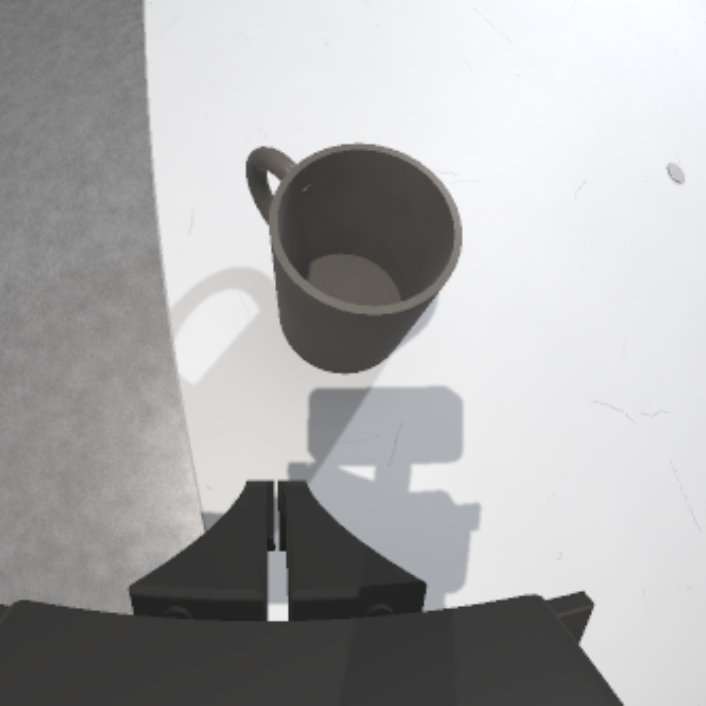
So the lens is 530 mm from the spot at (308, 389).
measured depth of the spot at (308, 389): 530 mm
